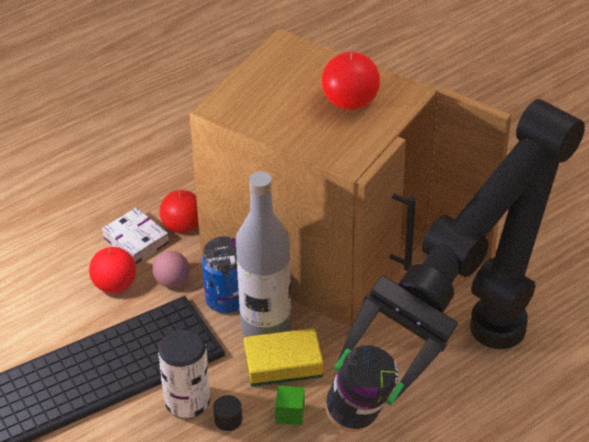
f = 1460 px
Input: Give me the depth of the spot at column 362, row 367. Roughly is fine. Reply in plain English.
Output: Close to 184cm.
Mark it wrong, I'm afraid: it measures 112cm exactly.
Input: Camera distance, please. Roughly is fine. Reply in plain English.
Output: I'll go with the given 112cm.
